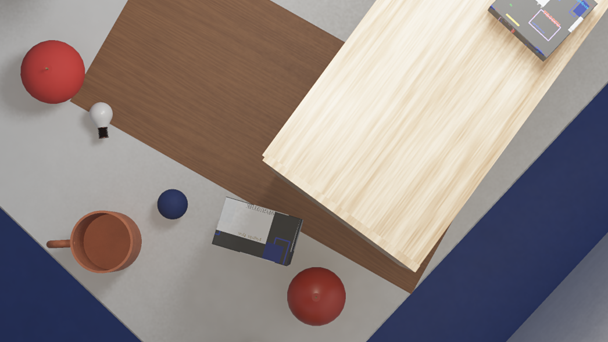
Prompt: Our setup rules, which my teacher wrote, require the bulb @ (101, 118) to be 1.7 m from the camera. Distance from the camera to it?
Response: 2.18 m

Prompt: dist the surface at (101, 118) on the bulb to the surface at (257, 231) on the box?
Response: 0.29 m

